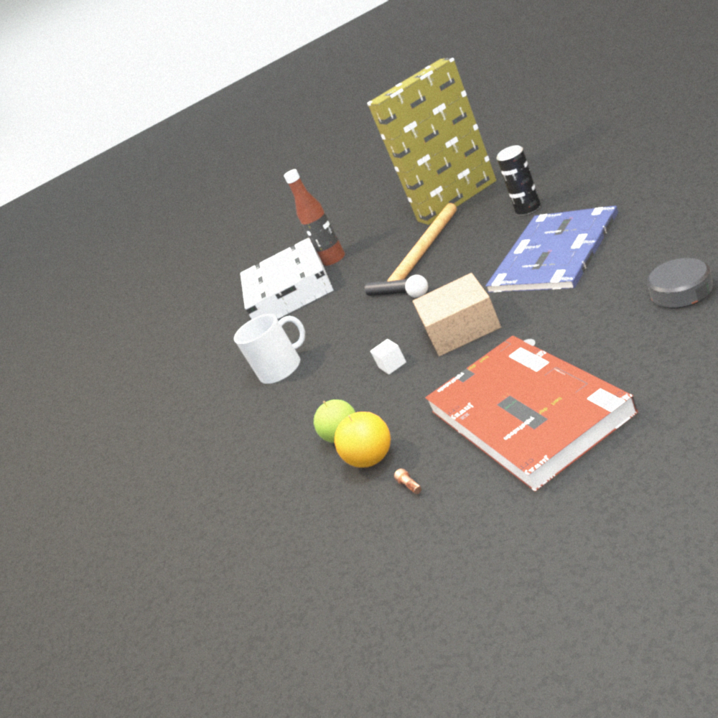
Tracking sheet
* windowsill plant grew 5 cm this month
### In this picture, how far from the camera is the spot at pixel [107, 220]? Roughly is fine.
321 cm

